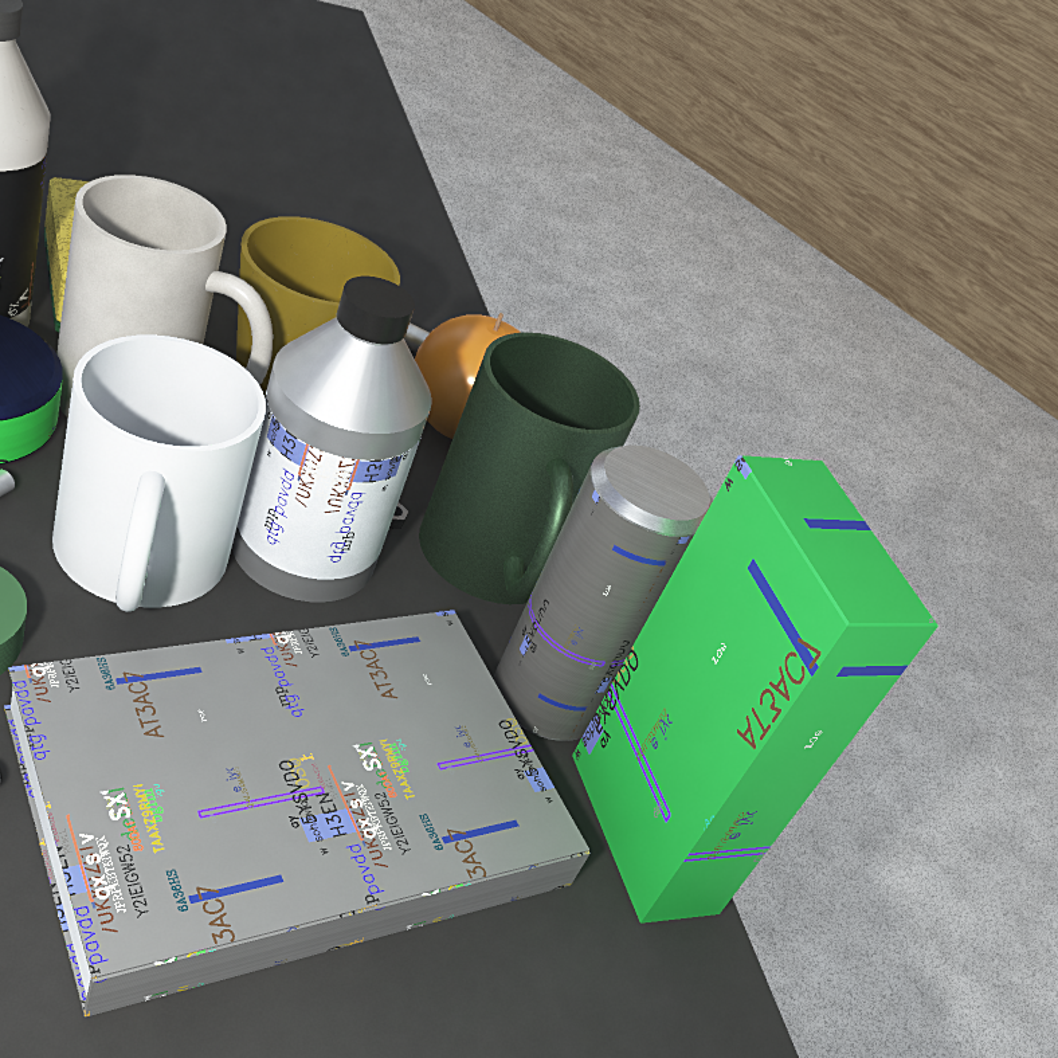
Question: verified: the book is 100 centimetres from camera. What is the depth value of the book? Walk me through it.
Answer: Distance = 100.0 cm, as given
No estimate is needed, so the answer is 100.0 cm.
